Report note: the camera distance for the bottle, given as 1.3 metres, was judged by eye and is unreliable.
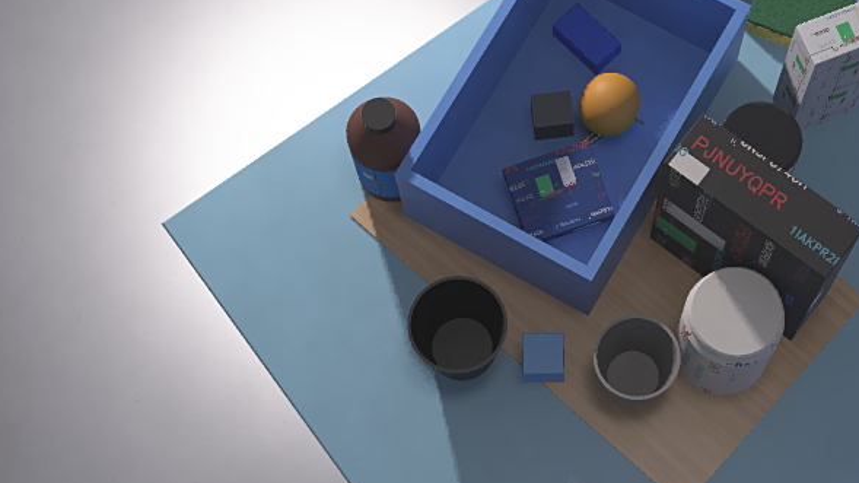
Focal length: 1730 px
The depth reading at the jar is 1.5 metres.
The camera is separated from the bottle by 1.5 metres.
